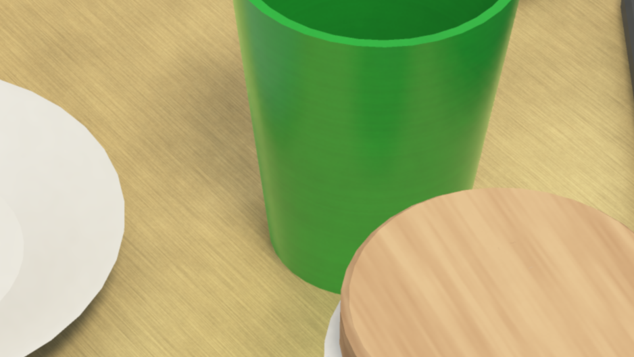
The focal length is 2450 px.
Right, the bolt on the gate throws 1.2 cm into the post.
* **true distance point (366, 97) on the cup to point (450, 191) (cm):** 6
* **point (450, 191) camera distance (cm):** 75
